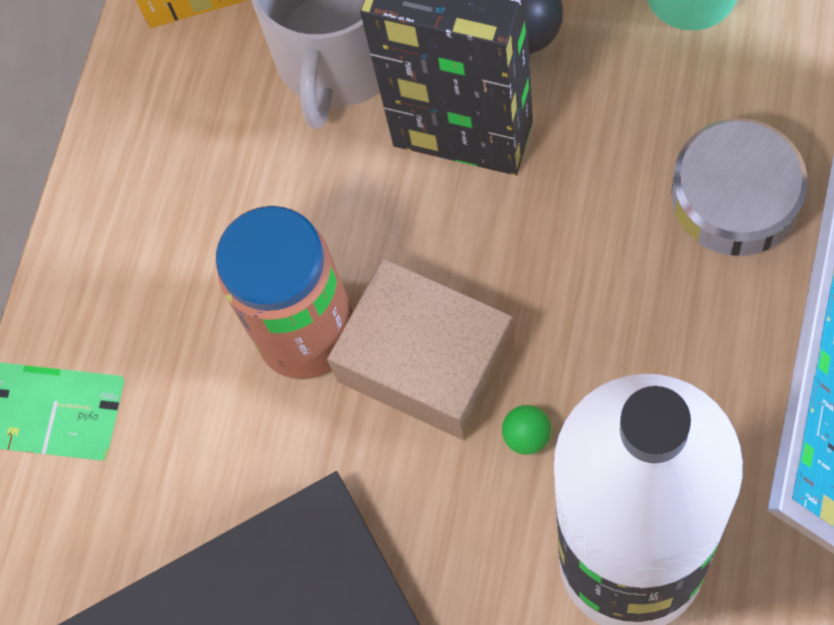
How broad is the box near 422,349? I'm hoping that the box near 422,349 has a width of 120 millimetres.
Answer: Around 94 millimetres.
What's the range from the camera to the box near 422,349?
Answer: Around 978 millimetres.
